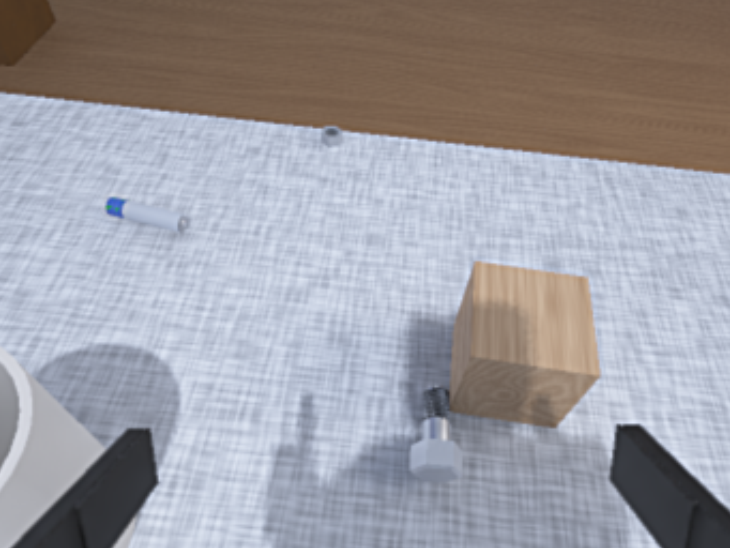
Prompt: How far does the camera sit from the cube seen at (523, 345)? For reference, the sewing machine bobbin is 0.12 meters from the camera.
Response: It's about 0.2 meters away.

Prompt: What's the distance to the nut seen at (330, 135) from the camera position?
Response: The nut seen at (330, 135) sits about 0.36 meters away.

